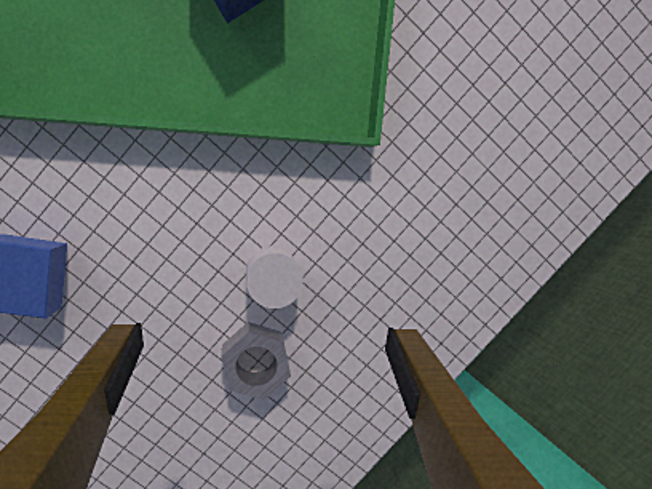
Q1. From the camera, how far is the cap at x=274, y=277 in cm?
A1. 21.3 cm

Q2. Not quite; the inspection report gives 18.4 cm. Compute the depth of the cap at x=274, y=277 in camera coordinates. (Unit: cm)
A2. 18.4 cm

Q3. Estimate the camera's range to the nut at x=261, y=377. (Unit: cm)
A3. 20.1 cm

